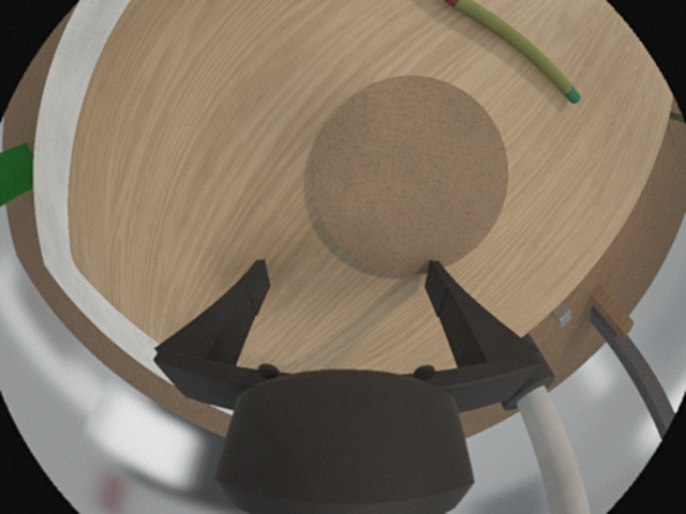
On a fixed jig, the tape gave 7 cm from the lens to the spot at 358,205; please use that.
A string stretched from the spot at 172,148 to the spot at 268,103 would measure 4 cm.
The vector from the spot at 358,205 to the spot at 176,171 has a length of 7 cm.
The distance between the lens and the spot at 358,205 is 7 cm.
